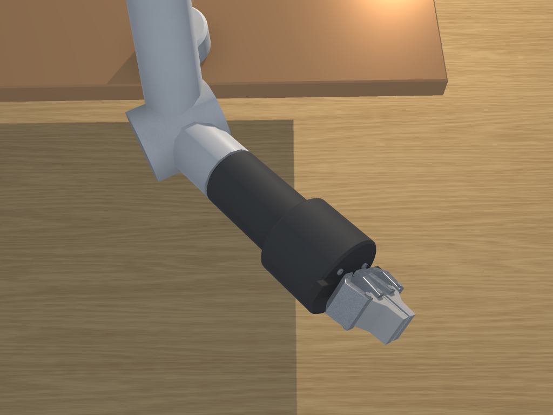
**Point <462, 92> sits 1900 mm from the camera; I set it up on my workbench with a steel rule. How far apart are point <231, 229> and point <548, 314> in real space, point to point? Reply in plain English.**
Straight line: 892 mm.

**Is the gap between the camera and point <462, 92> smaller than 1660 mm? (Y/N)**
N.

